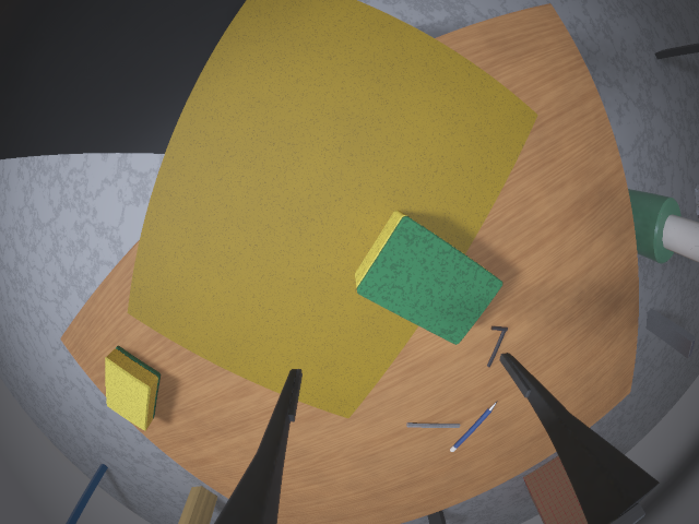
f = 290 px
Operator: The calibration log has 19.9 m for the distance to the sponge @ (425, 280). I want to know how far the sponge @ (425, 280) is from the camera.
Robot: I think there's been a mix-up: it looks like 19.9 cm, not 19.9 m.
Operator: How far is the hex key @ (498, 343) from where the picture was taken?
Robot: ~25.9 cm
